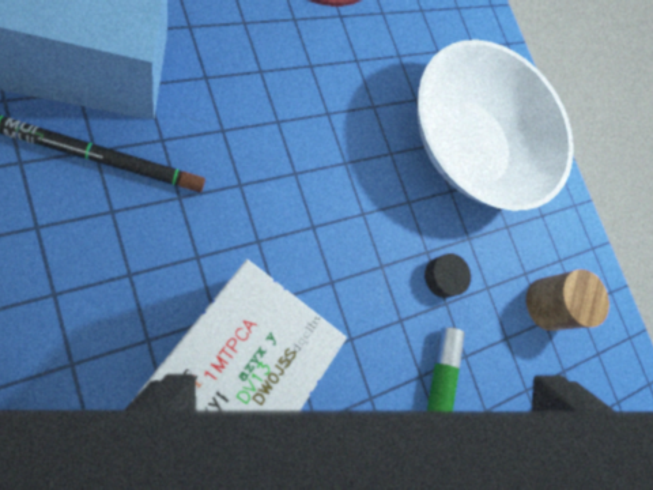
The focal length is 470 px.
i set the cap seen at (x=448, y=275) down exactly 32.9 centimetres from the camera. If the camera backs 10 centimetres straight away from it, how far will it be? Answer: 42.9 centimetres
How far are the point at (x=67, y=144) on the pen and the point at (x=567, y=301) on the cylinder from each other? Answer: 33.8 centimetres
